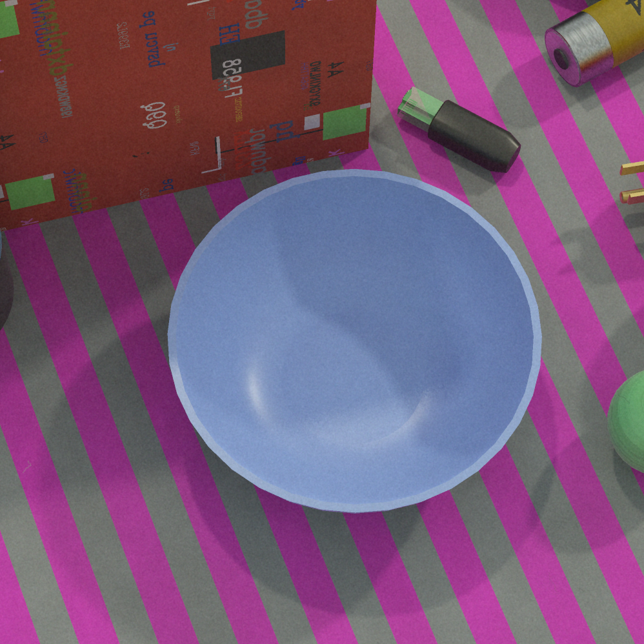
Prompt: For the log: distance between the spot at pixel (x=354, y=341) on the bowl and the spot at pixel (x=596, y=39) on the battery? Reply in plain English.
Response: 15 cm or so.

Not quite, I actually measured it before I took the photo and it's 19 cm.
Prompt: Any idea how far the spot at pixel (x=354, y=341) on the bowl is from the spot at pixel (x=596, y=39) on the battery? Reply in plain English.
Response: According to the information above, 19 cm.

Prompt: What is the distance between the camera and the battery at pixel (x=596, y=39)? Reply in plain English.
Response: That's 112 cm.

